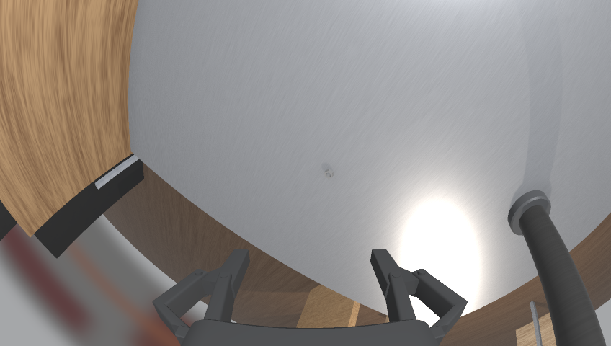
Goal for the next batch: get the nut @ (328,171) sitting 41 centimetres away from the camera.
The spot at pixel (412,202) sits 34 centimetres from the camera.
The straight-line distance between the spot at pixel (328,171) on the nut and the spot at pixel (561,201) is 45 centimetres.
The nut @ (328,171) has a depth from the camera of 35 centimetres.
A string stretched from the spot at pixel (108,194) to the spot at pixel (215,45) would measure 187 centimetres.
